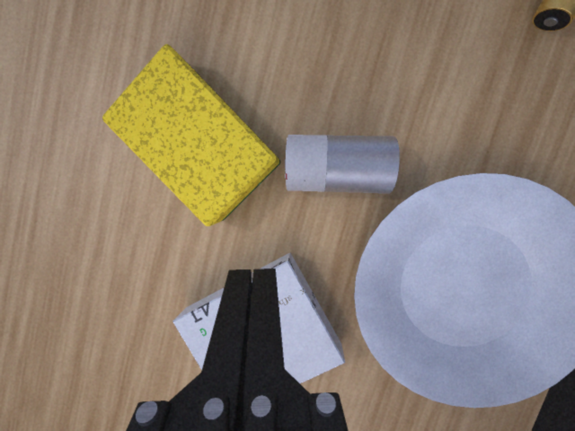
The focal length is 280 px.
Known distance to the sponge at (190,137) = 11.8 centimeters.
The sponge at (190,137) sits 11.8 centimeters from the camera.
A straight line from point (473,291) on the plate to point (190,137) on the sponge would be 14.6 centimeters long.
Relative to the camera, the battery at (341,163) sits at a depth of 11.2 centimeters.
